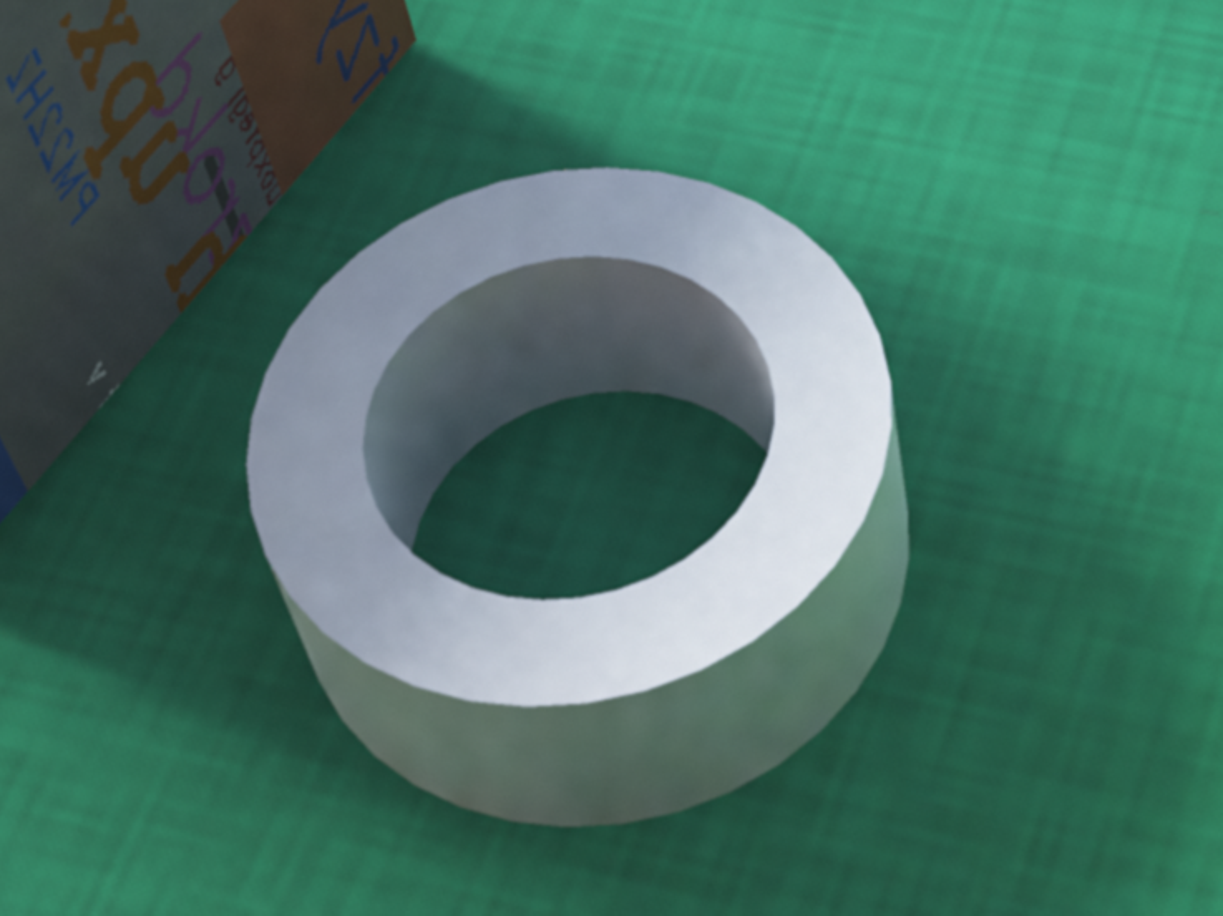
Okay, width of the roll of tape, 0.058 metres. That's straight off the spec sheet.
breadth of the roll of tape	0.058 metres
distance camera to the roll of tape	0.336 metres
